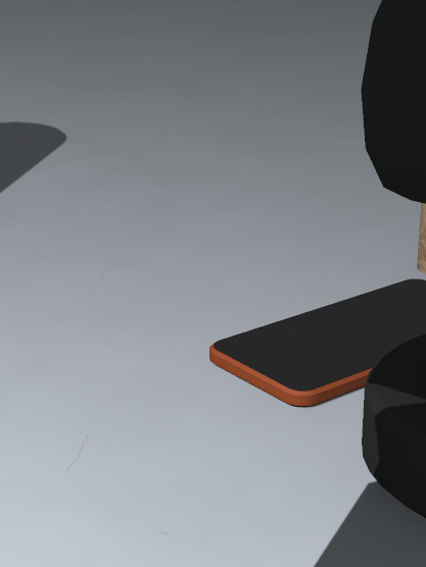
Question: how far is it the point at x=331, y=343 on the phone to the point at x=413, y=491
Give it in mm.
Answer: 147mm

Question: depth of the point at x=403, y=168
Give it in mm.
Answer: 501mm

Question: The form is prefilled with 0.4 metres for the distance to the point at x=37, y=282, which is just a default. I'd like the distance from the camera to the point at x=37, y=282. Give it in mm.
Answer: 742mm

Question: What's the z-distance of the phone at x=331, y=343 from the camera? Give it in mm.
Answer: 648mm

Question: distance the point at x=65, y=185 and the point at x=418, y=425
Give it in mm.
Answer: 446mm

